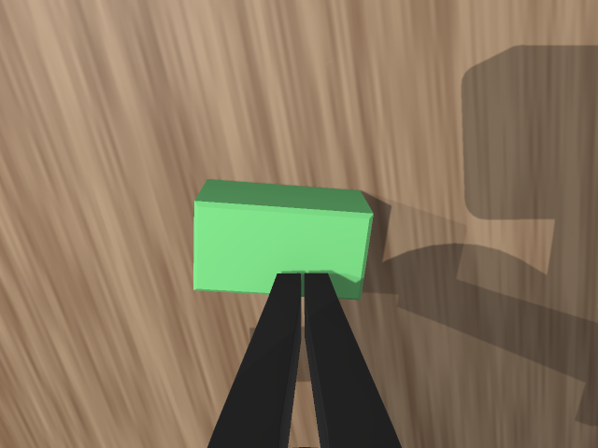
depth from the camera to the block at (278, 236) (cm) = 15
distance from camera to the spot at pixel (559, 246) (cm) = 19
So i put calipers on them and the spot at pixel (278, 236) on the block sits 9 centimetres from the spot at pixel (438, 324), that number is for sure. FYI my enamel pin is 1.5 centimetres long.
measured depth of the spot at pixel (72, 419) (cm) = 21
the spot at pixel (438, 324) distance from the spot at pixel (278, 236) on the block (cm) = 9
